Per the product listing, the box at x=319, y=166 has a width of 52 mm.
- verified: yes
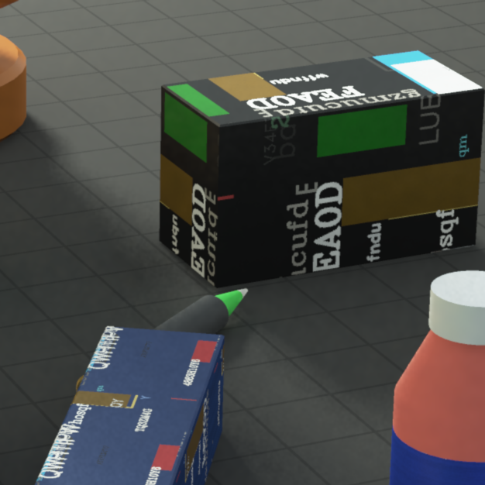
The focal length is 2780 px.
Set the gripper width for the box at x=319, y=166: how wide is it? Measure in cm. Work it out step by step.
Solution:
True span = 5.2 cm, as given
So the width is 5.2 cm.
